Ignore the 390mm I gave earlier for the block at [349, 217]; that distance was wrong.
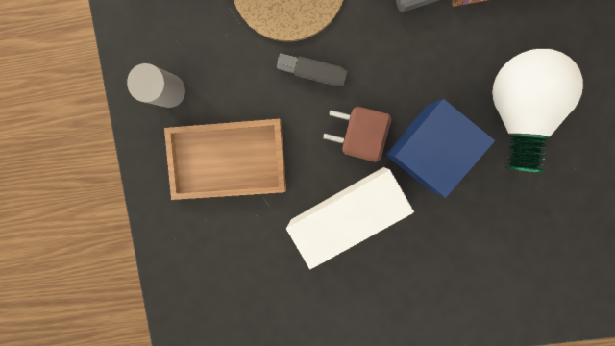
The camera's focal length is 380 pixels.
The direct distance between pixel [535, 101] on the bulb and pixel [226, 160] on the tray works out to 231mm.
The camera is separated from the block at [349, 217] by 281mm.
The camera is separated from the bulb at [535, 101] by 254mm.
